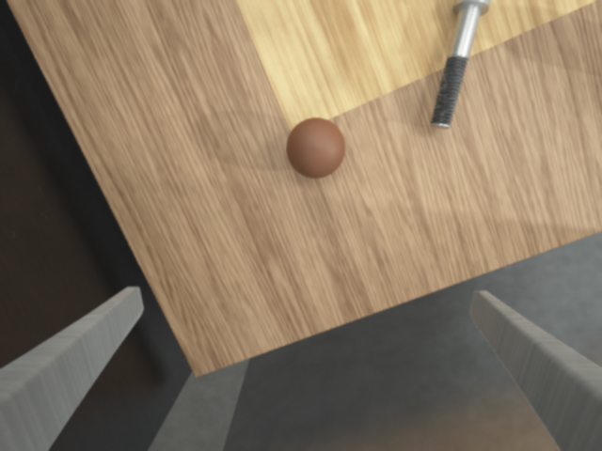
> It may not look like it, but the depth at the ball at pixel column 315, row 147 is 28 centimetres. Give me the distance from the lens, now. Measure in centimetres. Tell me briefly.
Based on your figure, 28 centimetres.
